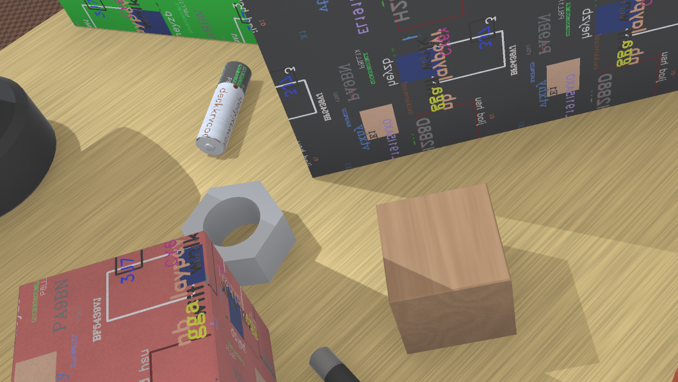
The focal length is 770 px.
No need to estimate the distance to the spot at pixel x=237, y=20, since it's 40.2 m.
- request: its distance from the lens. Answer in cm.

About 40.2 cm, going by the photo. Is 40.2 m a typo?

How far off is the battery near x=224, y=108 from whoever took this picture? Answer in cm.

37 cm

